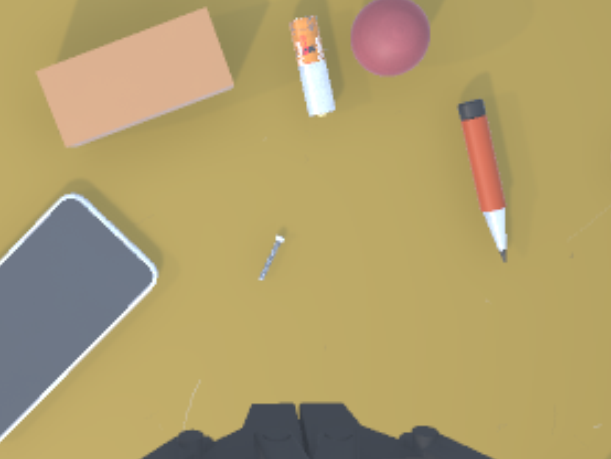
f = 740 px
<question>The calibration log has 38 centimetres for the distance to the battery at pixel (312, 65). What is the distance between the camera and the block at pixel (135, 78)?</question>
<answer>35.1 centimetres</answer>
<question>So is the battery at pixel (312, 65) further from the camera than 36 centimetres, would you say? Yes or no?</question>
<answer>yes</answer>
